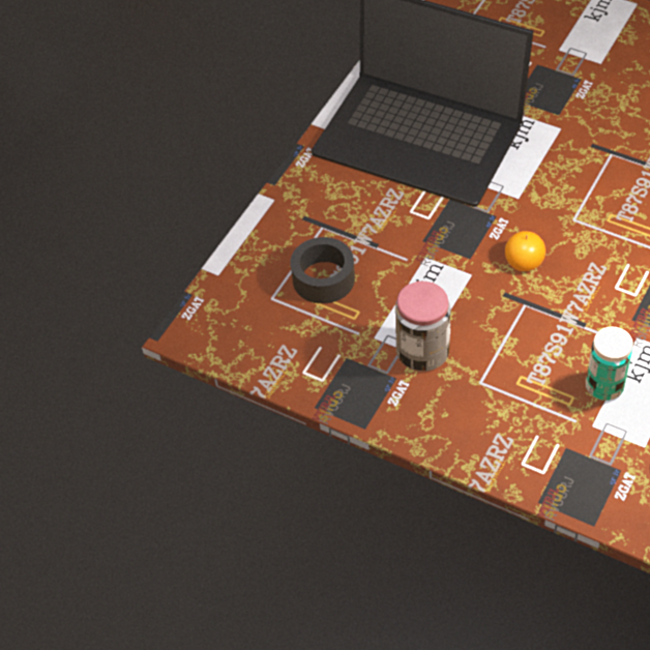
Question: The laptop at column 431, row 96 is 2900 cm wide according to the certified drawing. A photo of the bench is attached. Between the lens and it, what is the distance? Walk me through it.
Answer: 2900 cm can't be right, so I'll go by the picture.
True span ~ 32.9 cm
Edges: (359, 76), (521, 124)
Apparent span = sqrt((521 - 359)**2 + (124 - 76)**2) = 169 px
Focal length ~ 1370 px
Distance from the camera = focal length * true span / apparent span = 1370 * 32.9 / 169 = 266.7 cm
